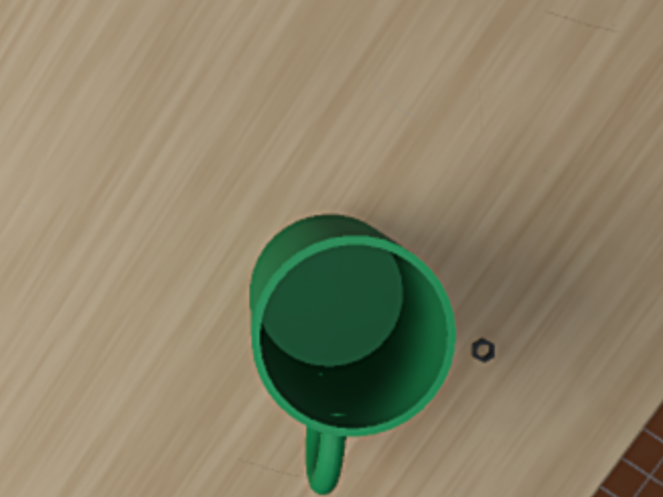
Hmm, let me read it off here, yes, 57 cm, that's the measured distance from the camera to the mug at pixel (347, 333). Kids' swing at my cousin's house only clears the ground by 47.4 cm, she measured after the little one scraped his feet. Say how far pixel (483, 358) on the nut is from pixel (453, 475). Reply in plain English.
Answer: From pixel (483, 358) on the nut to pixel (453, 475) it is 7.3 cm.
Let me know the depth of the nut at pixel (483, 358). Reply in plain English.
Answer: The distance from the camera to the nut at pixel (483, 358) is 57.7 cm.
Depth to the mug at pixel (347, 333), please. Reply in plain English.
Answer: The mug at pixel (347, 333) sits 57 cm from the camera.
